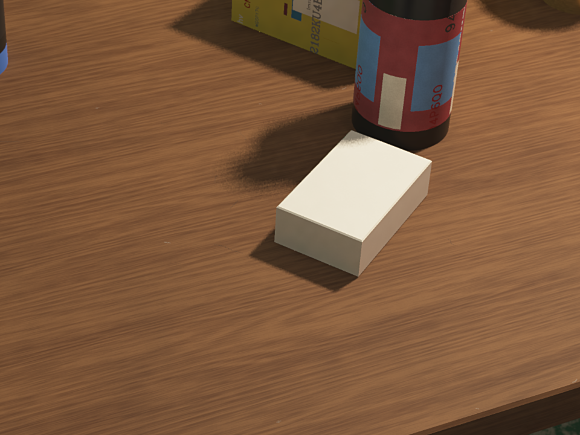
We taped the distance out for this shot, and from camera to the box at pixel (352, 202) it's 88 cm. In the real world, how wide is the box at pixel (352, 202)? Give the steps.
Distance from the camera = 88.0 cm (your figure)
Edge pixels: (313, 168), (392, 235)
Apparent size = sqrt((392 - 313)^2 + (235 - 168)^2) = 104 px
Focal length ≈ 1520 px
Physical size = distance from the camera * apparent size / focal length = 88.0 * 104 / 1520 = 6.0 cm
